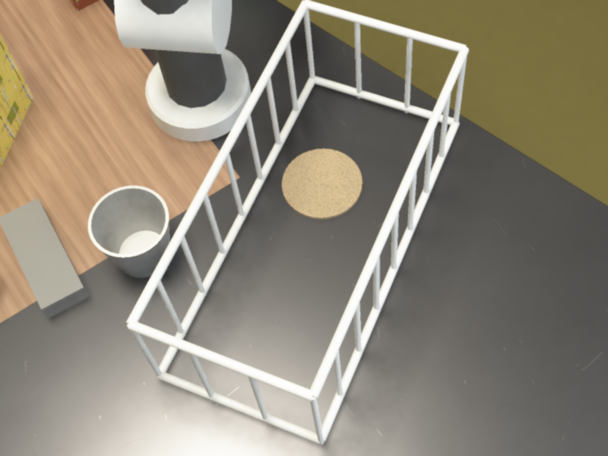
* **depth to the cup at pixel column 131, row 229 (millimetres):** 1068
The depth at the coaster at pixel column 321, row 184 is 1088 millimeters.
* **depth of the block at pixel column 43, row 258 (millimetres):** 1043
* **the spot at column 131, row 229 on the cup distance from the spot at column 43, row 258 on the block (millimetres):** 99
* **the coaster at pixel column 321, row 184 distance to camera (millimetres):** 1088
